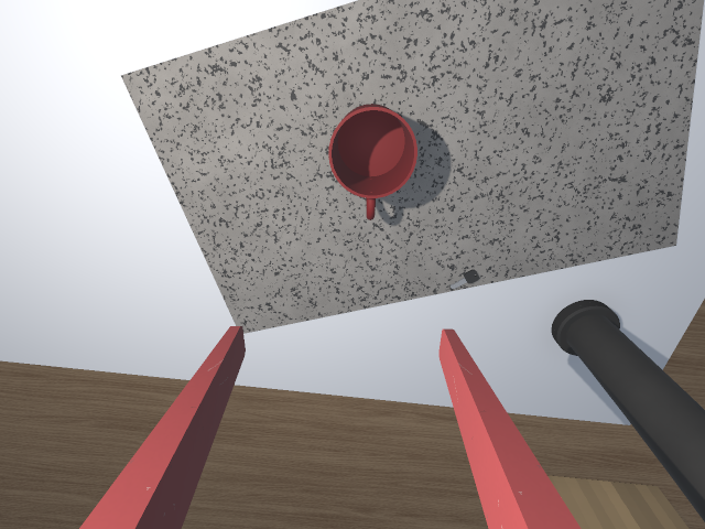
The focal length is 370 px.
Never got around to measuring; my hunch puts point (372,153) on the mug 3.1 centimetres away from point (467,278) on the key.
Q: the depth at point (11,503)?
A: approximately 191.1 centimetres
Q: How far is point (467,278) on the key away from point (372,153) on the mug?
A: approximately 22.4 centimetres
